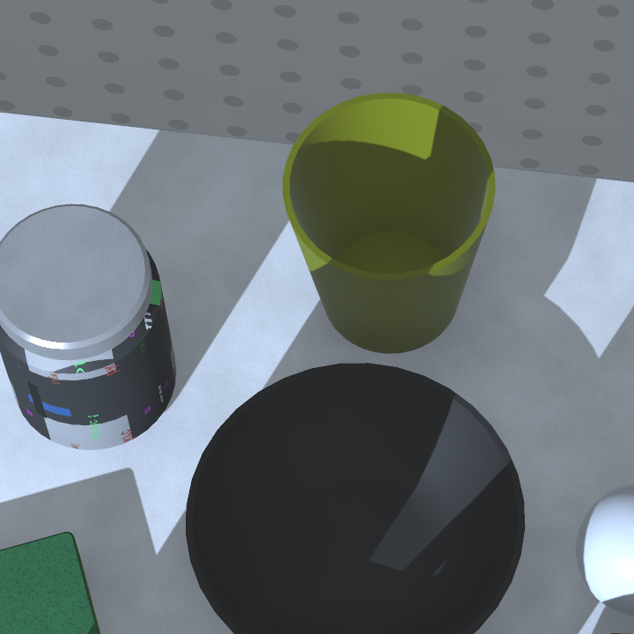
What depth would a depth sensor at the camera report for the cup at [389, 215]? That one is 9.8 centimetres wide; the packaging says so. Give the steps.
Actual size = 9.8 cm, as given
Edges: (283, 184), (476, 252)
Apparent size = sqrt((476 - 283)^2 + (252 - 184)^2) = 205 px
Focal length ≈ 2690 px
Distance from the camera = focal length * actual size / apparent size = 2690 * 9.8 / 205 = 128.6 cm
